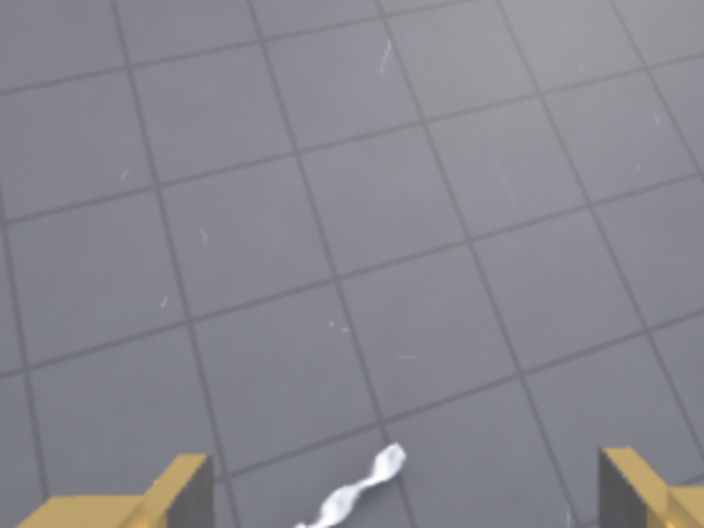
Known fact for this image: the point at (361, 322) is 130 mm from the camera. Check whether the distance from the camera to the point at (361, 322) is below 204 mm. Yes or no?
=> yes
